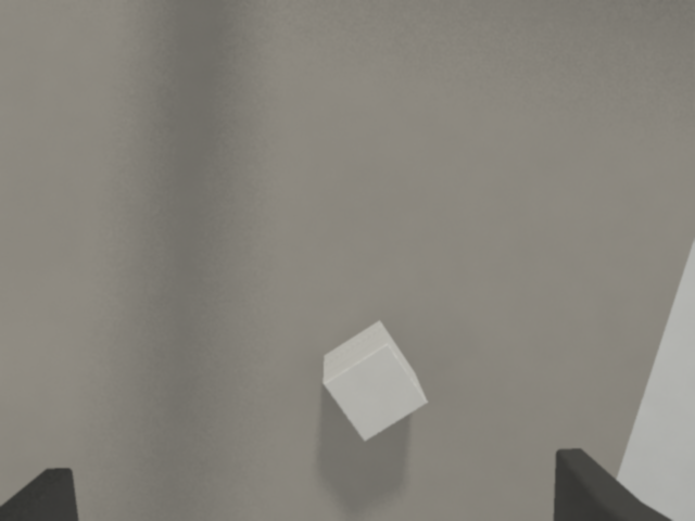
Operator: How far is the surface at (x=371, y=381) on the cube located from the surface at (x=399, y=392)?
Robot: 1.4 cm
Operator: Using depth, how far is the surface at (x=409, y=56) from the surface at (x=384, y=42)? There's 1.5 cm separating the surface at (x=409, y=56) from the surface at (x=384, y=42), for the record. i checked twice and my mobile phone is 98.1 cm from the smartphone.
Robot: 1.5 cm
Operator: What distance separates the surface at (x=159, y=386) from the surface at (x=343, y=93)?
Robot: 19.7 cm
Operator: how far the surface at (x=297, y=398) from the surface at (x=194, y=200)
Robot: 12.9 cm
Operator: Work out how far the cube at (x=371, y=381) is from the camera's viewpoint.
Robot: 23.5 cm
